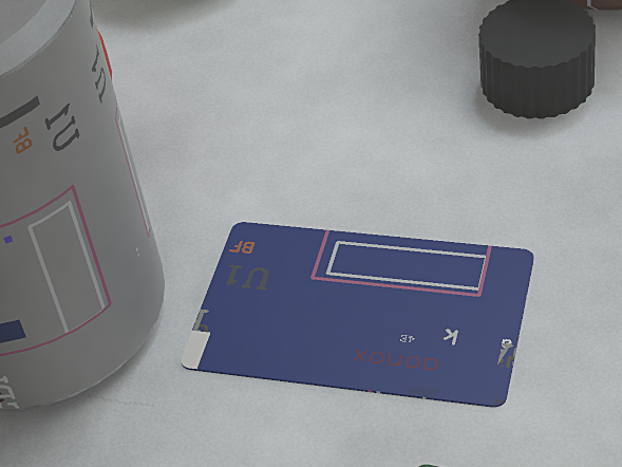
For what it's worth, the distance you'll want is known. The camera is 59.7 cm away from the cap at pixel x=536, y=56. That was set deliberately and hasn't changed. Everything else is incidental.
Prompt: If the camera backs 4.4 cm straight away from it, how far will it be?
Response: 64.1 cm

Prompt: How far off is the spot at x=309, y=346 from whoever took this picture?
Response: 53.9 cm

